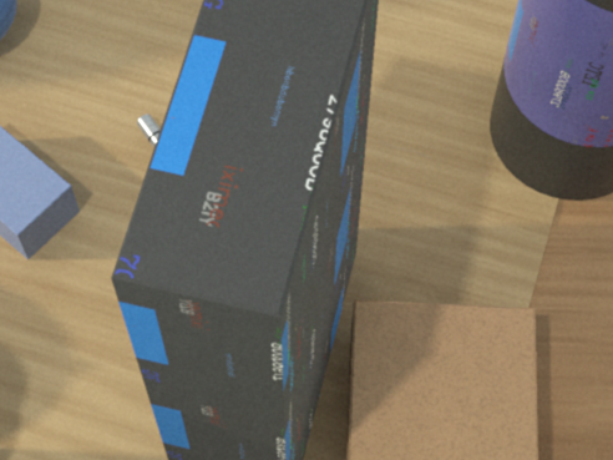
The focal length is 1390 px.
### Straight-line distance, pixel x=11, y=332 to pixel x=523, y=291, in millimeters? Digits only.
179

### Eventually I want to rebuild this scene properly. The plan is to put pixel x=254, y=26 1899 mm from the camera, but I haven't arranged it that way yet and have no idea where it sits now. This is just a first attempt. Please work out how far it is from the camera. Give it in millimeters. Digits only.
319

